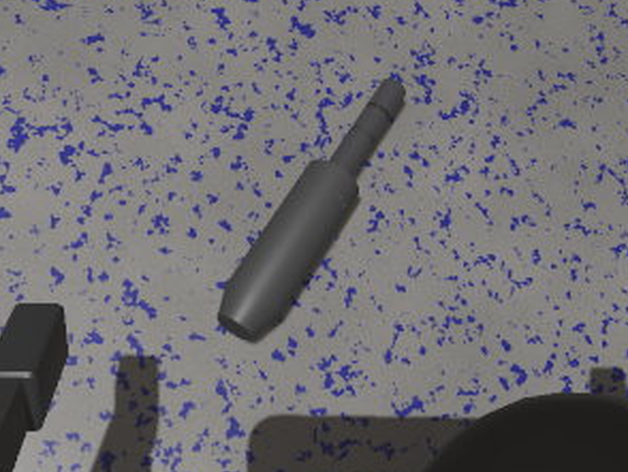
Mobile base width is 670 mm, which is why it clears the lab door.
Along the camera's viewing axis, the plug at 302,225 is 209 mm out.
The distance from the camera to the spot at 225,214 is 220 mm.
